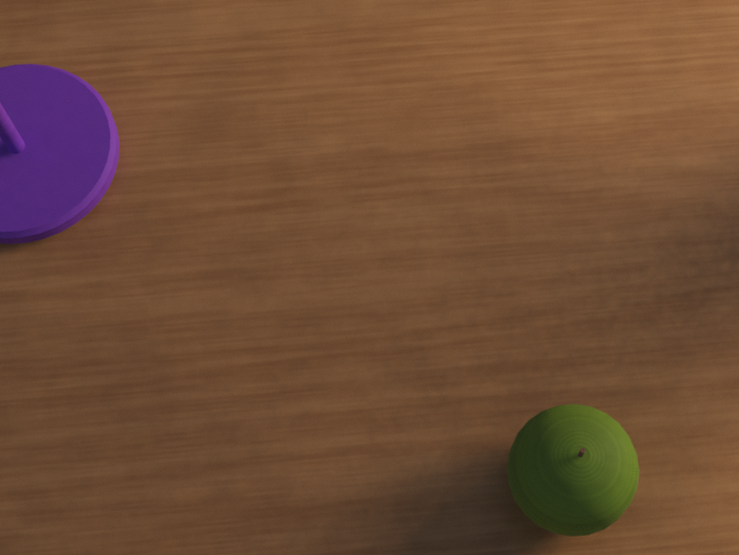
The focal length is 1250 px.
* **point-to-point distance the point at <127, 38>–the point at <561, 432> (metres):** 0.383
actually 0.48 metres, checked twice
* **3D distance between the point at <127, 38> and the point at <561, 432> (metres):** 0.48
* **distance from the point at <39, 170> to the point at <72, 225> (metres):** 0.048
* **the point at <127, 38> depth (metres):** 1.012
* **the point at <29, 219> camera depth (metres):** 0.935
